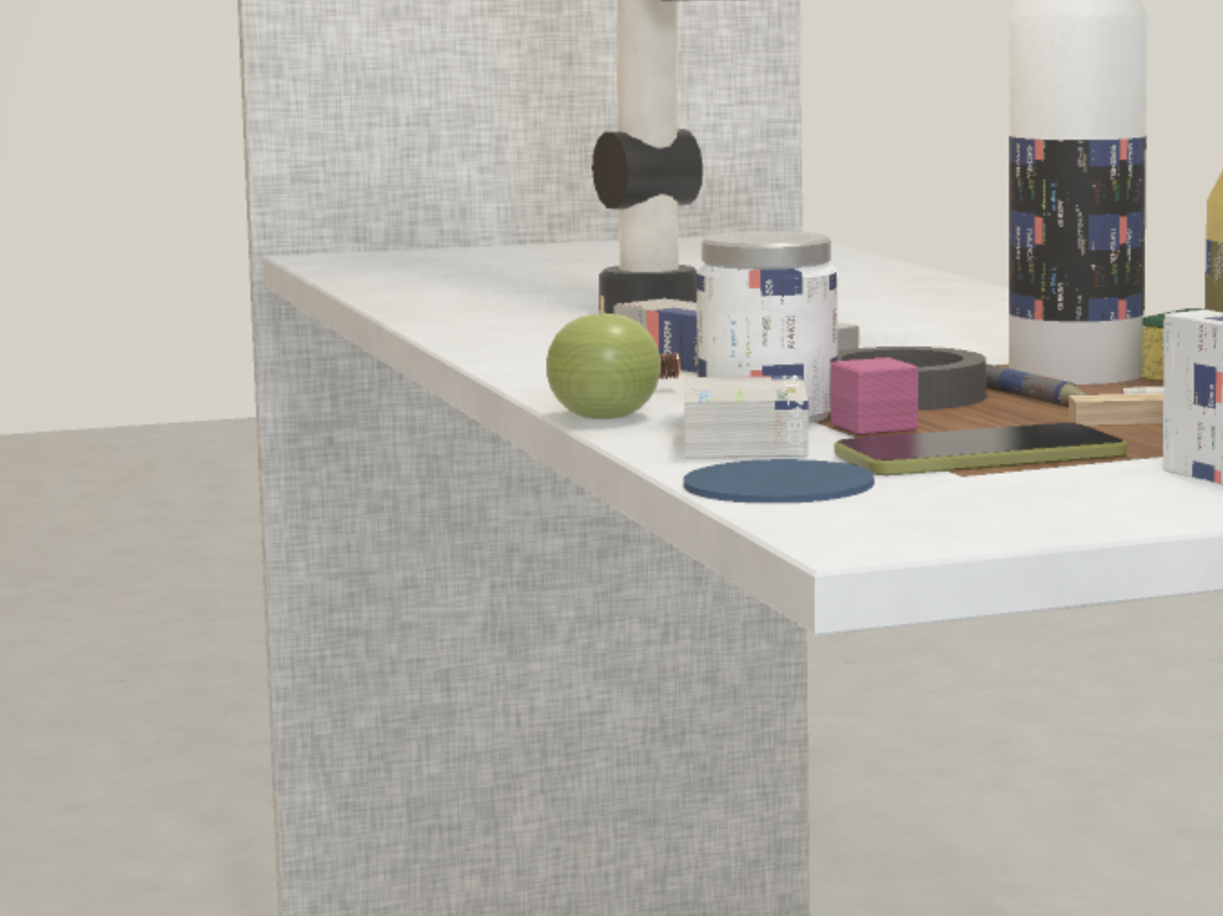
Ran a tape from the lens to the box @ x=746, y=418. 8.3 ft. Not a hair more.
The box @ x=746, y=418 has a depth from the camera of 8.3 ft.
